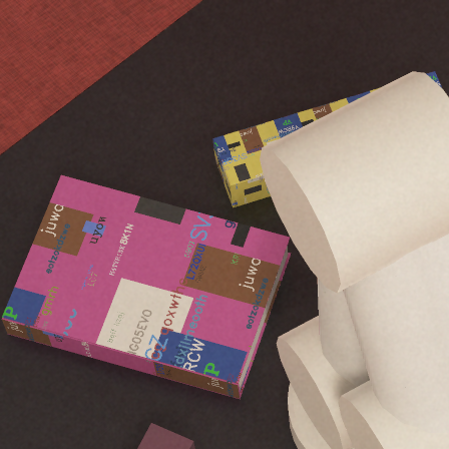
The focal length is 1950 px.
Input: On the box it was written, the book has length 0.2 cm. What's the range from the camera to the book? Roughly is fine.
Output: 1.5 m
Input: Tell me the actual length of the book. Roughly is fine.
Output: About 0.2 m, going by the photo. Is 0.2 cm a typo?
